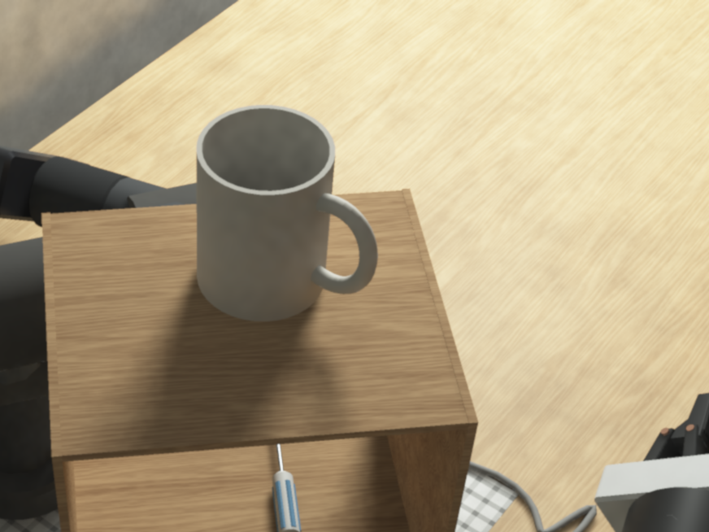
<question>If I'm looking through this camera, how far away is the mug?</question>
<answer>Approximately 78.6 cm</answer>
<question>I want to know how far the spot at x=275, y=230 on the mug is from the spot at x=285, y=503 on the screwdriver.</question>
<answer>Approximately 24.2 cm</answer>
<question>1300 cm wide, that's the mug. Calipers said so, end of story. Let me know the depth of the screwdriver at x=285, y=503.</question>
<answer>Approximately 96.4 cm</answer>
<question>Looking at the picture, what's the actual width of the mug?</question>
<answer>About 9 cm, going by the photo. Is 1300 cm a typo?</answer>
